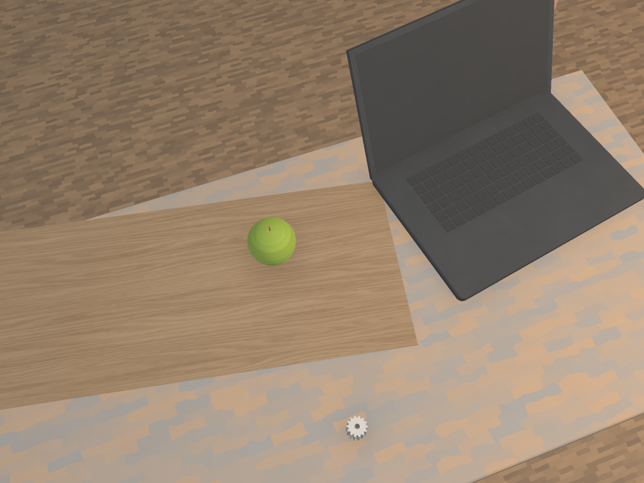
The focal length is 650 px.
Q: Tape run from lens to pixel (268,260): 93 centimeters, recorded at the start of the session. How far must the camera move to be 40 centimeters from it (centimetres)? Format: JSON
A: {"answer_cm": 53}
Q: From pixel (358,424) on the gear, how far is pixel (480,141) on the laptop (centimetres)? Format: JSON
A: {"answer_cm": 50}
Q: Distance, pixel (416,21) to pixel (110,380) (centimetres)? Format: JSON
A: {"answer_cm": 65}
